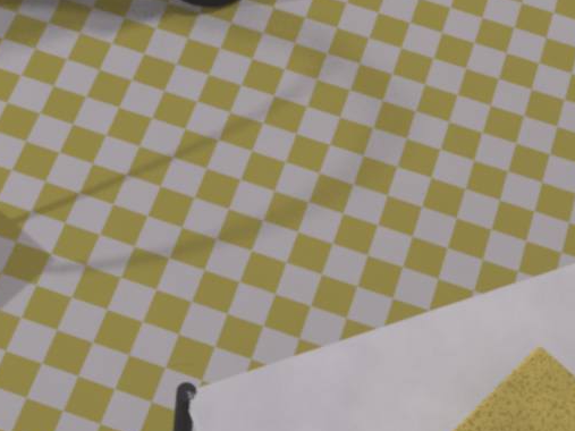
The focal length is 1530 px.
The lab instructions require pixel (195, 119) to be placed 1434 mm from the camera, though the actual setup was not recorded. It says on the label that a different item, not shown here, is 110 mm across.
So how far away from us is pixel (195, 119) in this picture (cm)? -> 113.5 centimeters
